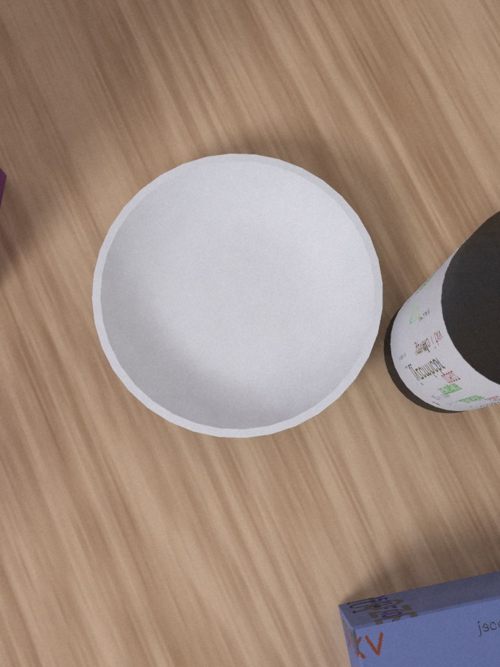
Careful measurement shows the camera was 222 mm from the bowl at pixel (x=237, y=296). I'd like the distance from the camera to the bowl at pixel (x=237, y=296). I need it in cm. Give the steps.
Distance = 22.2 cm, as given
So the depth is 22.2 cm.
